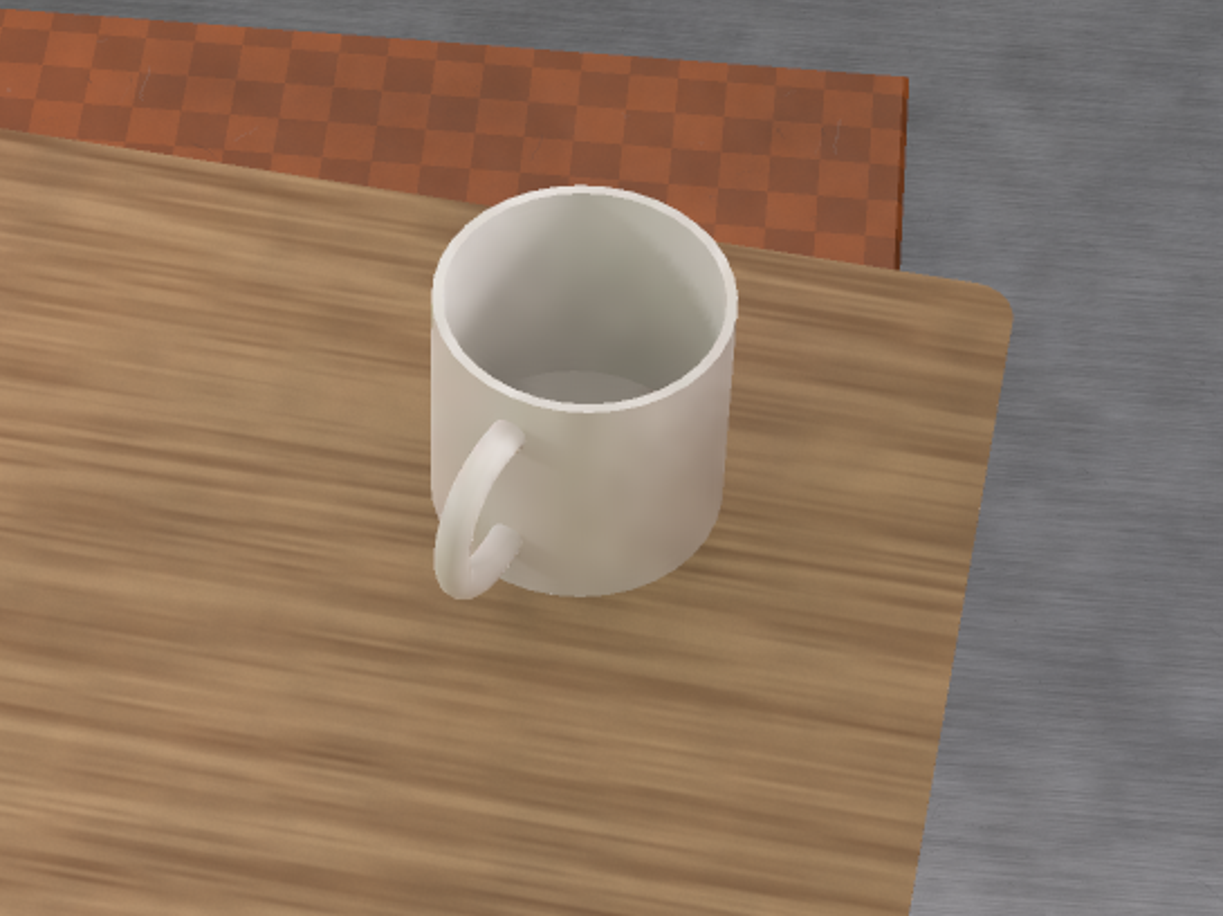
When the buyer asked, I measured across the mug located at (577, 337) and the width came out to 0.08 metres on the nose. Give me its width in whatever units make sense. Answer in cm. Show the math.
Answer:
True span = 8.0 cm (given)
No estimate is needed, so the answer is 8.0 cm.
